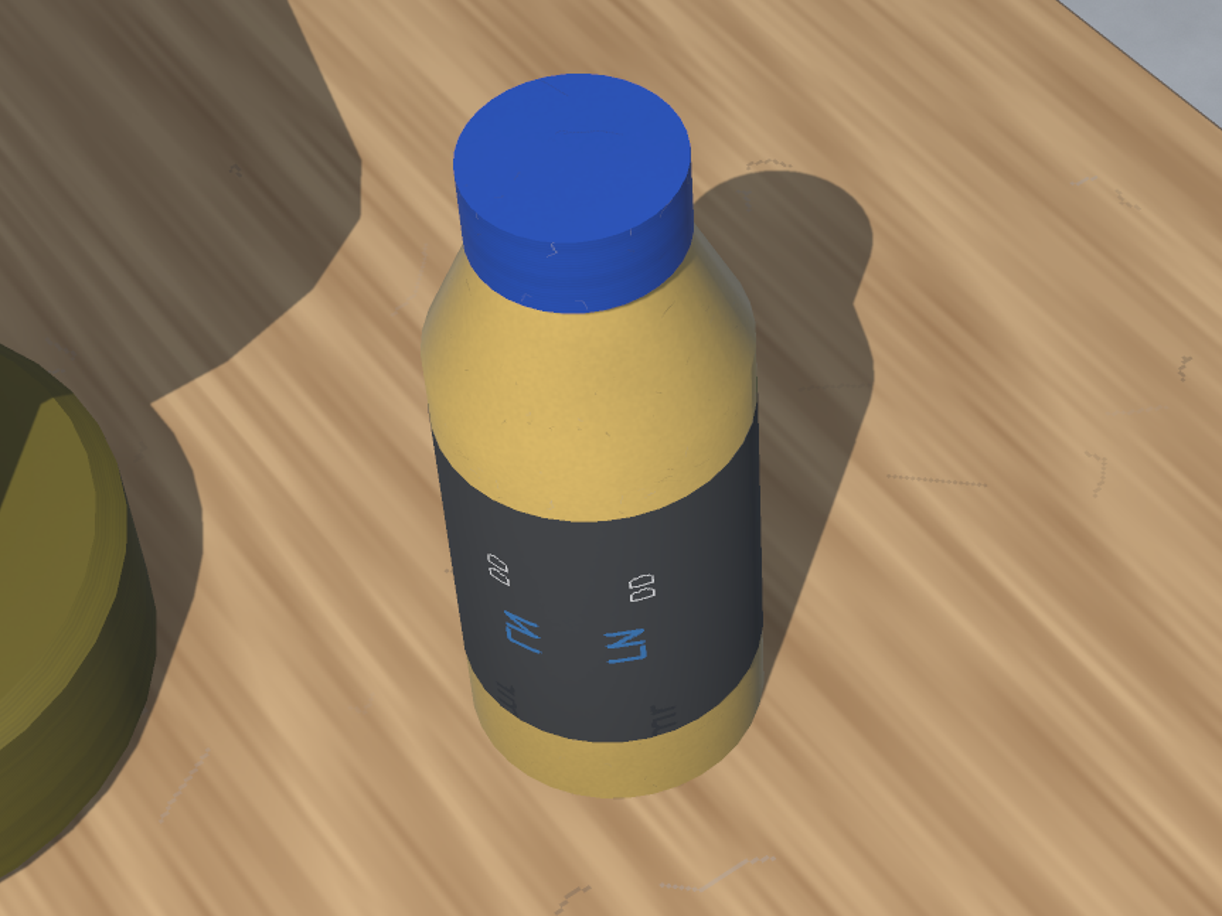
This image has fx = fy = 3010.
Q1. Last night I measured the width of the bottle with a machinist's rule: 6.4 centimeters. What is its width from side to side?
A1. Based on your figure, 6.4 centimeters.

